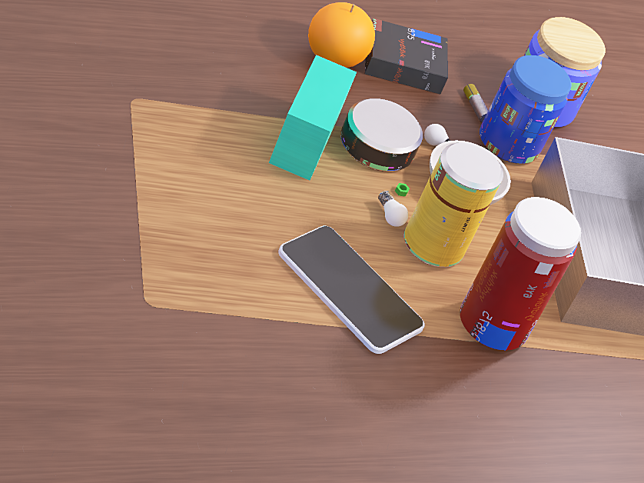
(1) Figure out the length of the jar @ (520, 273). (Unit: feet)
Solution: ~0.5 feet
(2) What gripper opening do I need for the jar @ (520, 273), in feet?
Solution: ~0.2 feet
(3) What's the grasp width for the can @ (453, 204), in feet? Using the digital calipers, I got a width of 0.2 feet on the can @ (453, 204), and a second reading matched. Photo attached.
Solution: 0.2 feet
